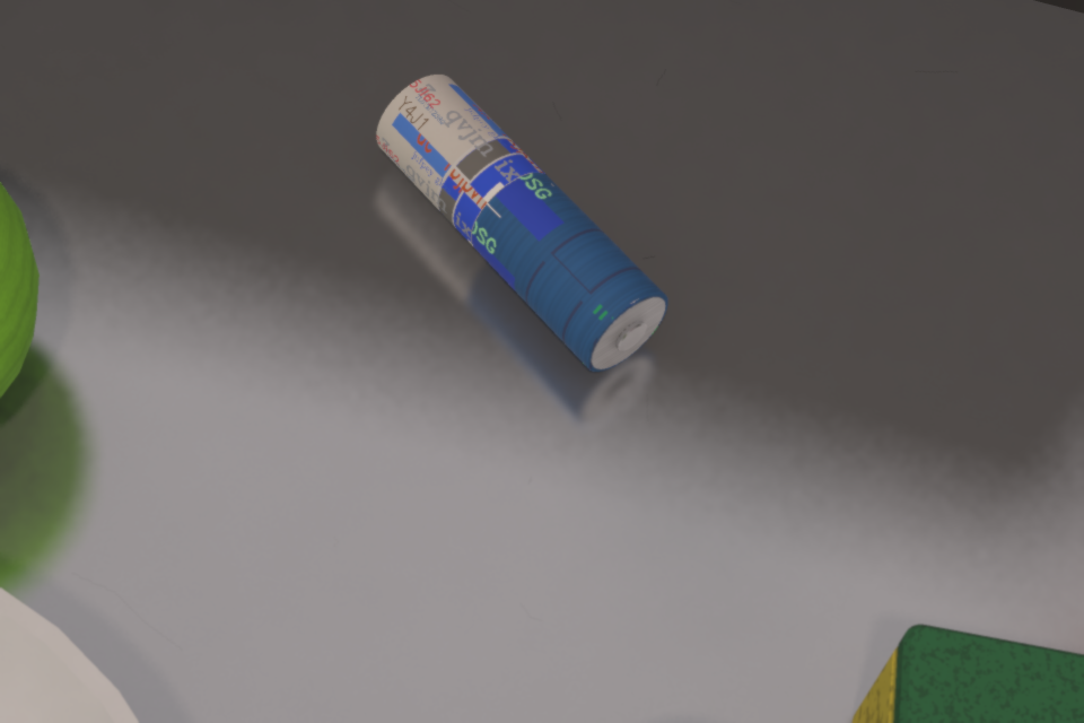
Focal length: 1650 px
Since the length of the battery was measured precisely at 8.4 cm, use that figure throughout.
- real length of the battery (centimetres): 8.4
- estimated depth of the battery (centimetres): 37.4
